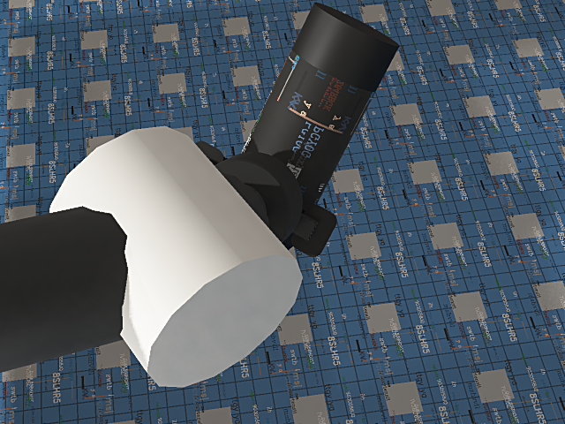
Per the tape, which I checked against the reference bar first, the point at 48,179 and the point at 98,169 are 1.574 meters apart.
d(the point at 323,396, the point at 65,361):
0.49 meters.
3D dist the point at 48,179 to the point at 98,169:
1.574 meters.
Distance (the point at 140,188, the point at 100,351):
1.34 meters.
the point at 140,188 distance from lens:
0.545 meters.
